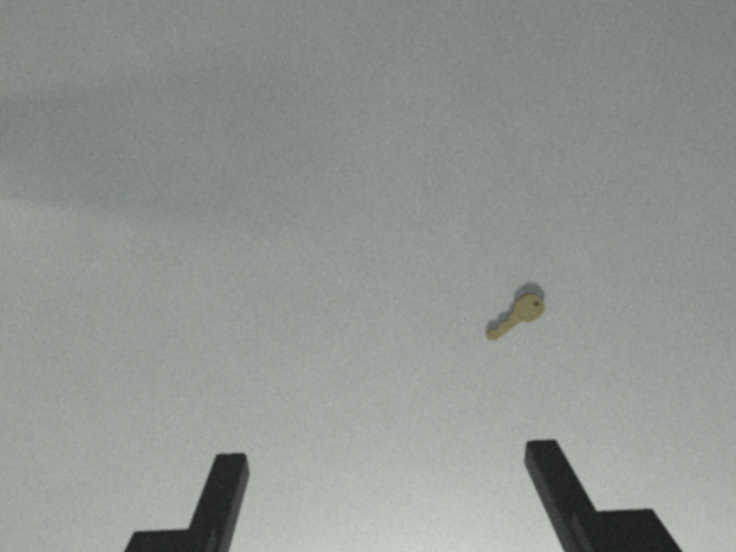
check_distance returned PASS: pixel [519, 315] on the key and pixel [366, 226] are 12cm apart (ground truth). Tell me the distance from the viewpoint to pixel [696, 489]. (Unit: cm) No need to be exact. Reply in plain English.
It's 38cm away.
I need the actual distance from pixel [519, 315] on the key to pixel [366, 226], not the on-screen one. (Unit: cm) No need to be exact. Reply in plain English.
Based on your figure, 12cm.
